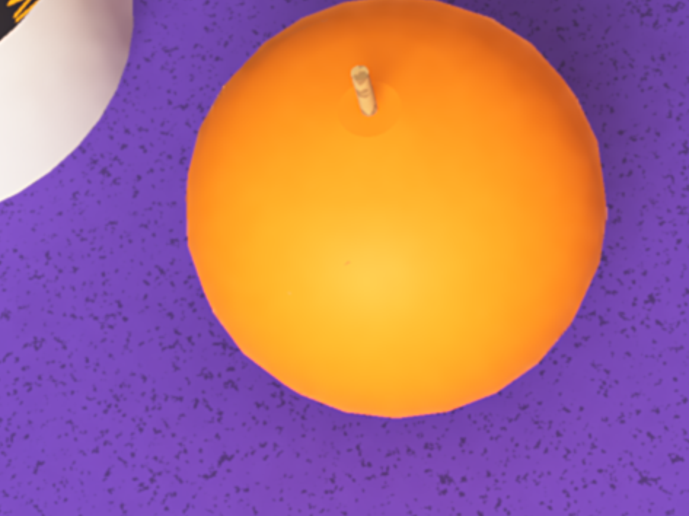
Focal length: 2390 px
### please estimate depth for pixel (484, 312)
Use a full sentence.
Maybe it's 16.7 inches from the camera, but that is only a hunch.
In camera coordinates, pixel (484, 312) has a depth of 13.7 inches.

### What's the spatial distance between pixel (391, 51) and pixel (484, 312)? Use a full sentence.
Pixel (391, 51) and pixel (484, 312) are 1.6 inches apart.

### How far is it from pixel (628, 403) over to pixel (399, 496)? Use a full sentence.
A straight line from pixel (628, 403) to pixel (399, 496) would be 1.6 inches long.

